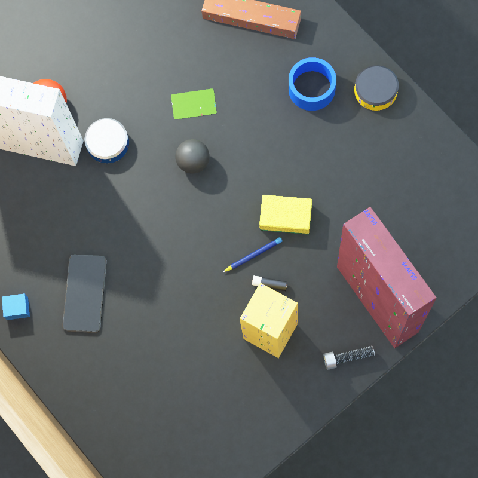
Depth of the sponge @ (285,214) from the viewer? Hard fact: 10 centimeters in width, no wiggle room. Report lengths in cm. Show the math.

True span ≈ 10.0 cm (your figure)
Edge pixels: (260, 212), (310, 216)
Apparent span = √((310 - 260)² + (216 - 212)²) = 50 px
Focal length ≈ 1250 px
Depth = focal length · true span / apparent span = 1250 · 10.0 / 50 = 250.0 cm
